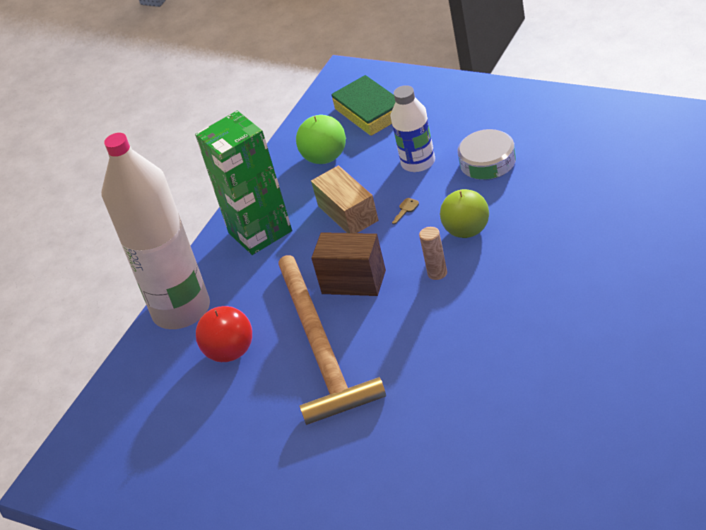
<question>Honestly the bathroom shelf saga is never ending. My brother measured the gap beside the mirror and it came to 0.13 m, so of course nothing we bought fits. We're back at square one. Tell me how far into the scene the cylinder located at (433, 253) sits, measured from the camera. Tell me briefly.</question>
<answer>Roughly 1.92 m from the viewpoint.</answer>
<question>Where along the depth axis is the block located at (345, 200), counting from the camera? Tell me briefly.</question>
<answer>Approximately 2.04 m.</answer>
